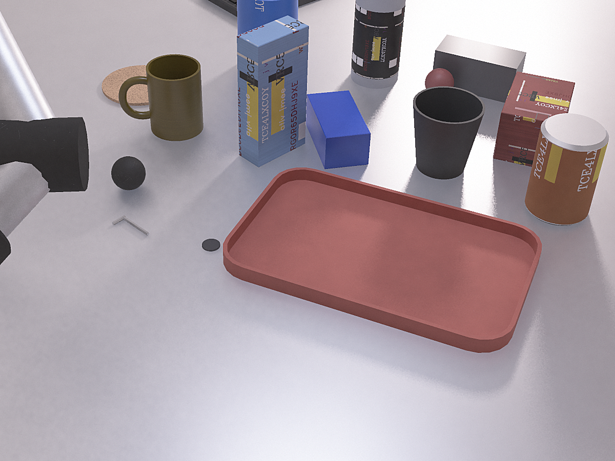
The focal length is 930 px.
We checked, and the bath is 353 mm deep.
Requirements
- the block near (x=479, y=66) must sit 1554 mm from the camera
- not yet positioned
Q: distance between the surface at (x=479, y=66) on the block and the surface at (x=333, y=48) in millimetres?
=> Between the surface at (x=479, y=66) on the block and the surface at (x=333, y=48), the distance is 235 mm.
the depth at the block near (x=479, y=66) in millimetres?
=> Relative to the camera, the block near (x=479, y=66) sits at a depth of 1264 mm.
